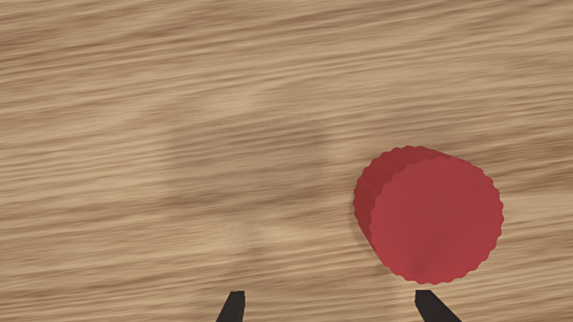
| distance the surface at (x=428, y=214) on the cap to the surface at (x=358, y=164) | 38 millimeters |
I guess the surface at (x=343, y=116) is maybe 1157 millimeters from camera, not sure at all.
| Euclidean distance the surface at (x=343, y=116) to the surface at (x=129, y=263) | 122 millimeters |
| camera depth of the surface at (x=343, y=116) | 147 millimeters |
